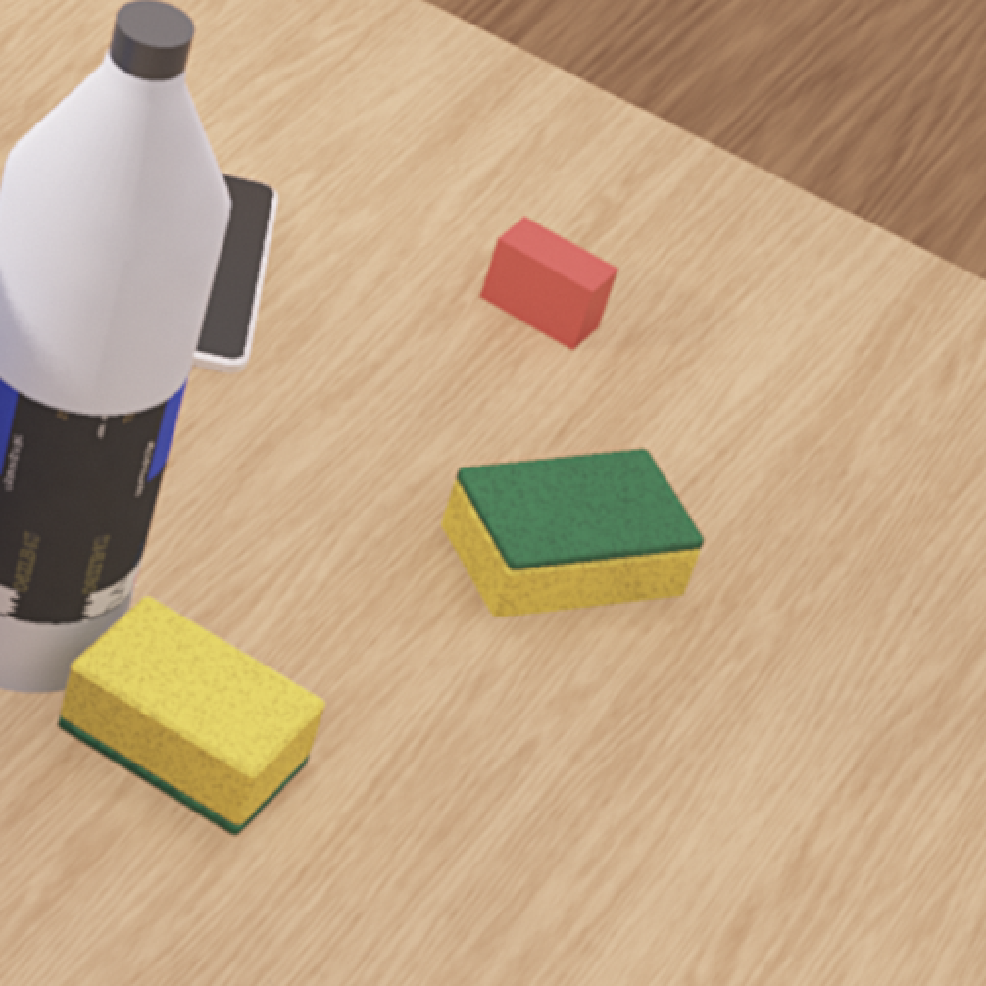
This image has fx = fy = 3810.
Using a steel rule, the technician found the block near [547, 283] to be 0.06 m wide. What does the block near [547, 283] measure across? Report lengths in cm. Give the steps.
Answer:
Physical size = 6.0 cm, as given
Answer: 6.0 cm
